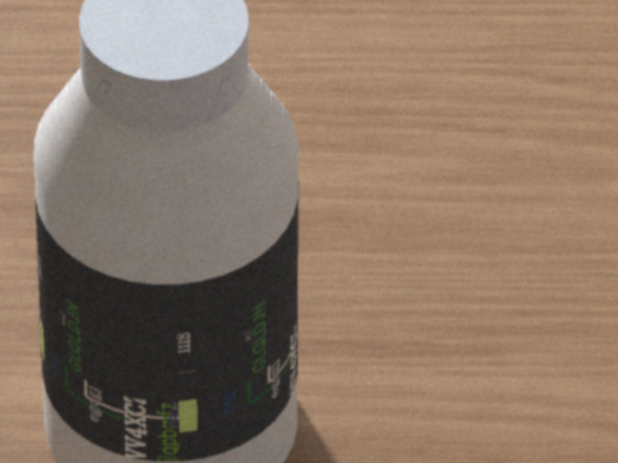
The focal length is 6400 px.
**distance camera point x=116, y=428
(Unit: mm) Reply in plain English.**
1179 mm.

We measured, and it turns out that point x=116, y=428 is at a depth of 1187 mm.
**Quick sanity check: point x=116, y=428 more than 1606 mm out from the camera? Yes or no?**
No

